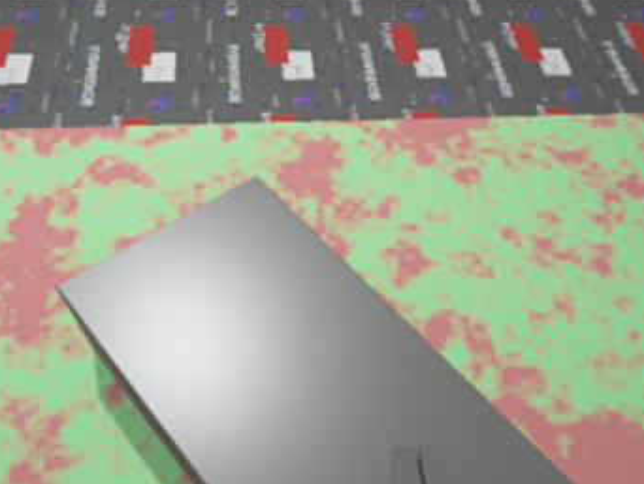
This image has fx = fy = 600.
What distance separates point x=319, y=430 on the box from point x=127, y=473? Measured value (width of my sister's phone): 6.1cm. about 7cm
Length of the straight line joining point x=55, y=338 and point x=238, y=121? about 111.4cm
